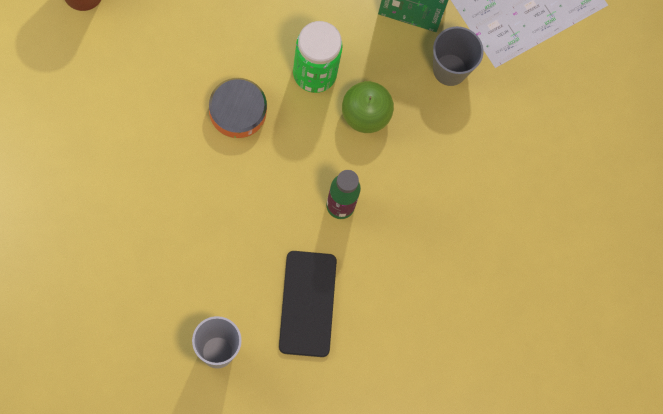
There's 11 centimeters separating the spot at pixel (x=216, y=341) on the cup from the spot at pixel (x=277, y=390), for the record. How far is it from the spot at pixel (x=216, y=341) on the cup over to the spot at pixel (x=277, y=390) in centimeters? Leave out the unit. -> 11
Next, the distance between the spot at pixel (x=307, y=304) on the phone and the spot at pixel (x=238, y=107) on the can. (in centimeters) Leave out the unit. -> 30
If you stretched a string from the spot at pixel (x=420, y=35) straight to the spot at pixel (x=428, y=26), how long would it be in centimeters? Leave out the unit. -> 2
